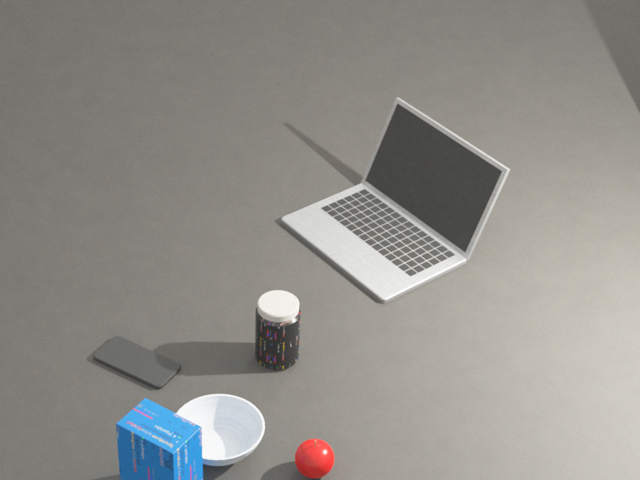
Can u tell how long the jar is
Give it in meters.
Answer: It comes to about 0.13 m.
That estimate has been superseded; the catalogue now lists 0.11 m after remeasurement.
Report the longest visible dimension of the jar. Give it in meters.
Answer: It's 0.11 m long.
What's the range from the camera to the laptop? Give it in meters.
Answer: 2.15 m from the camera.
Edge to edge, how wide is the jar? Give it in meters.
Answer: 0.06 m wide.
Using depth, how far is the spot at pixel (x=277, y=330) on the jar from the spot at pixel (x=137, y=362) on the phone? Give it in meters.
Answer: I get 0.2 m.
